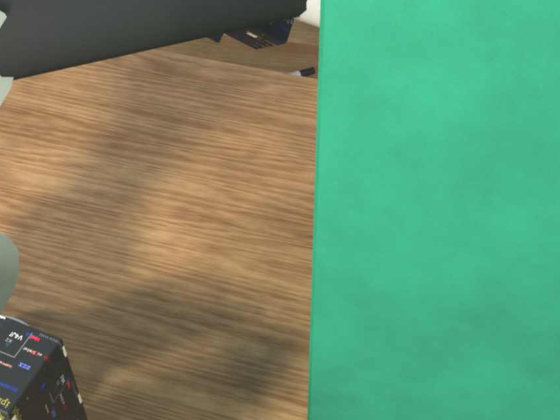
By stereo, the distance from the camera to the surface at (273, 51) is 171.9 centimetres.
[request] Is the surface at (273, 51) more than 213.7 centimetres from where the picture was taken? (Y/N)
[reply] N.
